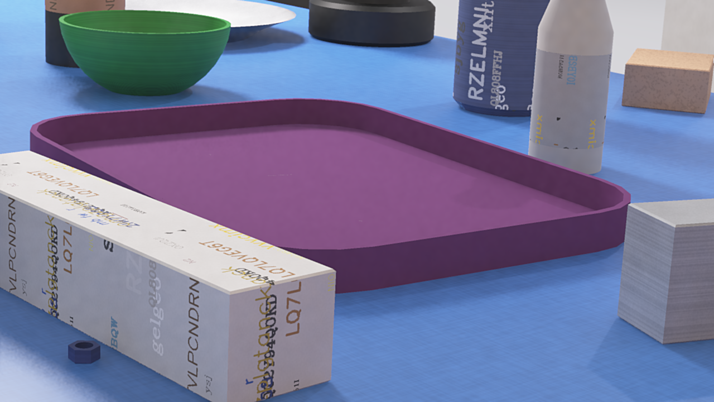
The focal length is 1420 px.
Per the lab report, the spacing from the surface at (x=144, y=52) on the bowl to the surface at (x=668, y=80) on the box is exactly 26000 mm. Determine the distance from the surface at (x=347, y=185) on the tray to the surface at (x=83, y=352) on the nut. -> 273 mm
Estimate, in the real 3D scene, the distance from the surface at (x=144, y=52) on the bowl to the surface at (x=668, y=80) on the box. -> 26000 mm can't be right. It looks like about 366 mm.
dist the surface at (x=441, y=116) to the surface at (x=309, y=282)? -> 491 mm
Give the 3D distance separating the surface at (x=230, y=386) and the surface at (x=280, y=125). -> 437 mm
